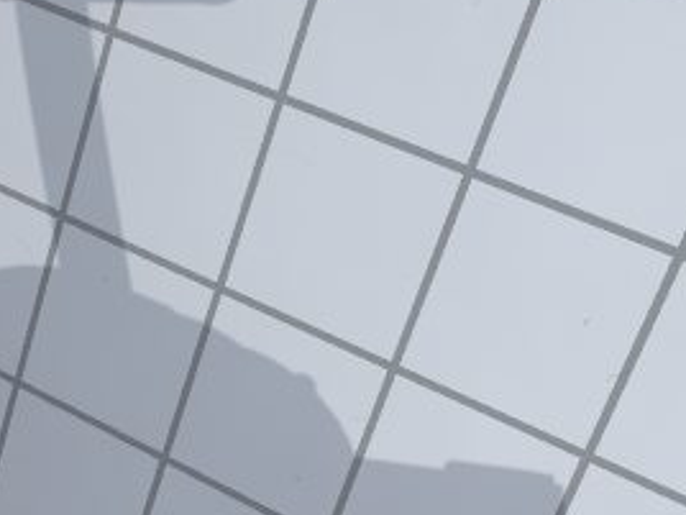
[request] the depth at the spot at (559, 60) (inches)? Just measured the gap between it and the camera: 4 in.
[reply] It's 4 in.
